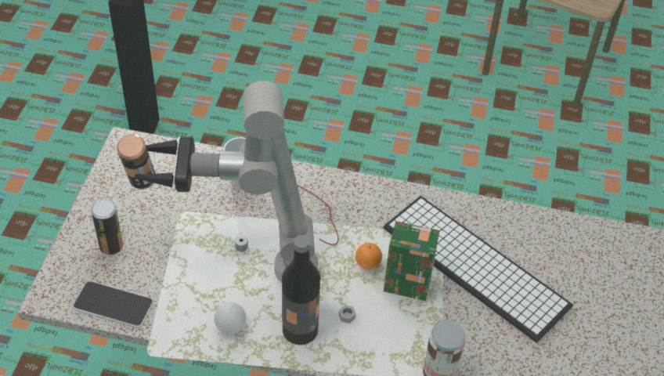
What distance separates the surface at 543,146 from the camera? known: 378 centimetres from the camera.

378 centimetres from the camera.

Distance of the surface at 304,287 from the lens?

The depth is 195 centimetres.

